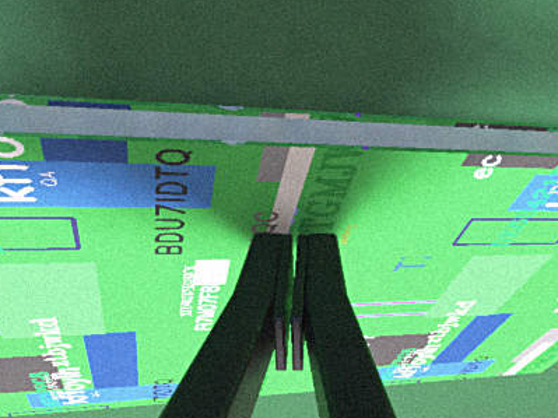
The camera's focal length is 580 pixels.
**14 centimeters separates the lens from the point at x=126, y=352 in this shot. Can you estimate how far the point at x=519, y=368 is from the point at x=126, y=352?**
~12.5 centimeters.

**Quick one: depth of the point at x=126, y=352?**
14 centimeters.

